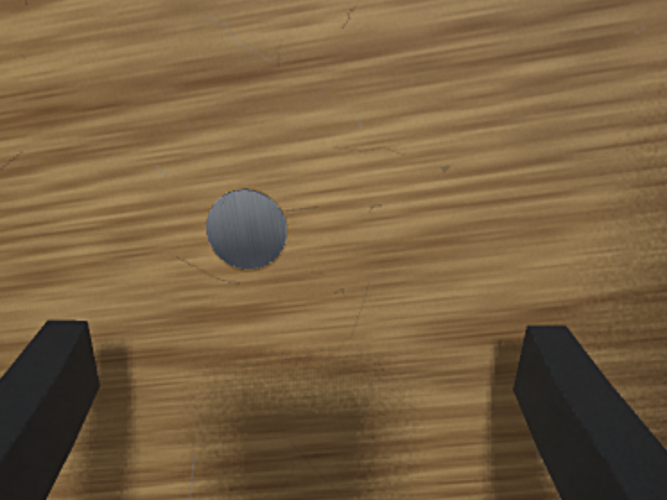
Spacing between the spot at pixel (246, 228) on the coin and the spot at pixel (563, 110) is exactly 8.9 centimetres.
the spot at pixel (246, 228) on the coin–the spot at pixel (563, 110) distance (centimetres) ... 8.9
